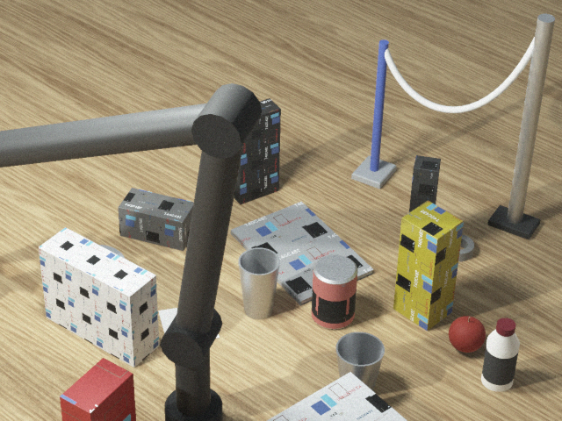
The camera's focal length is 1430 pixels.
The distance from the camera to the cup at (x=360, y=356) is 7.6 ft.
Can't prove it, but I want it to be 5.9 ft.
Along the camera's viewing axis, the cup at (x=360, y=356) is 7.6 ft out.
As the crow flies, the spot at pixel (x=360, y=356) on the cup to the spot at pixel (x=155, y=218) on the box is 1.6 ft.
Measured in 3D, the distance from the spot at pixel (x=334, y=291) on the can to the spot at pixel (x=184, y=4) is 3.6 ft.
